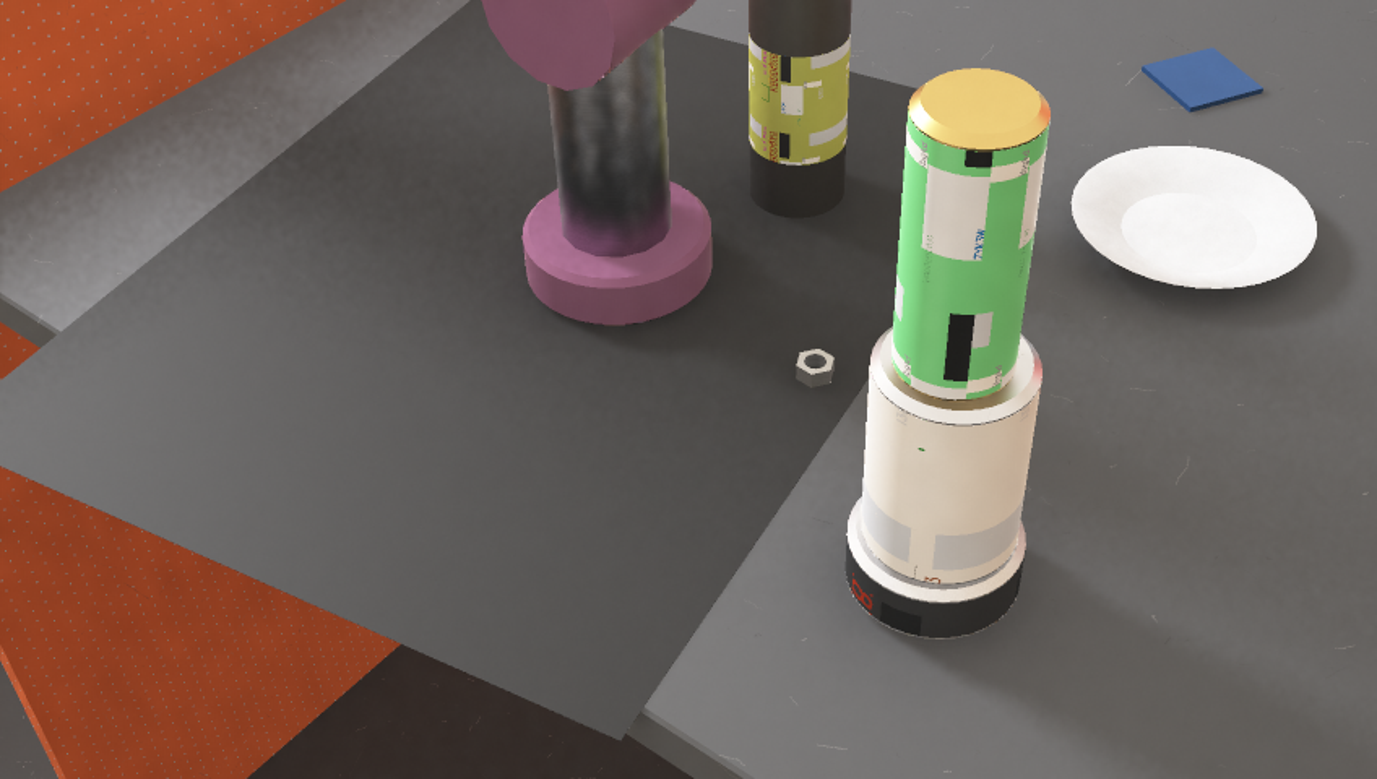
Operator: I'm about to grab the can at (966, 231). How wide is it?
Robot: Approximately 0.052 metres
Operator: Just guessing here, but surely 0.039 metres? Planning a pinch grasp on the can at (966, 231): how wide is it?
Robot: Approximately 0.052 metres
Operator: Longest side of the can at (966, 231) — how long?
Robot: Approximately 0.138 metres
